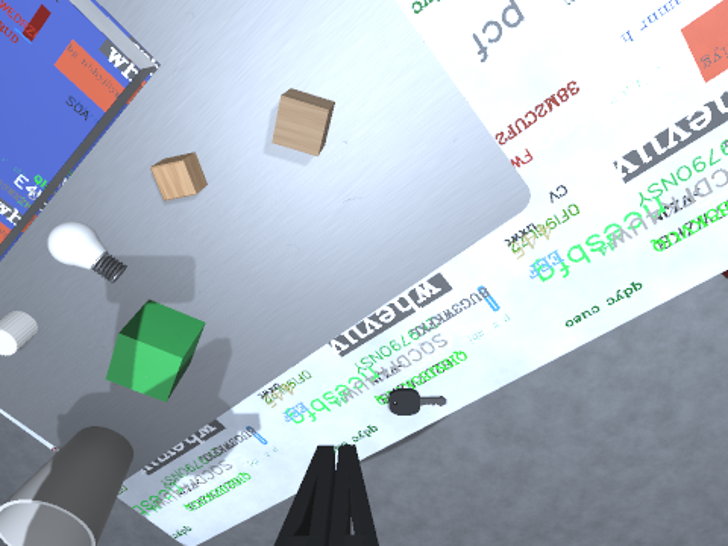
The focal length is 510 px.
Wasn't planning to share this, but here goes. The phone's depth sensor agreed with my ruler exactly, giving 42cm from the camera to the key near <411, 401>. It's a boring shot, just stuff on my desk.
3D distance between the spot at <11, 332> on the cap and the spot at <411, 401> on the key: 31.3cm
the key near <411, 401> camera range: 42cm
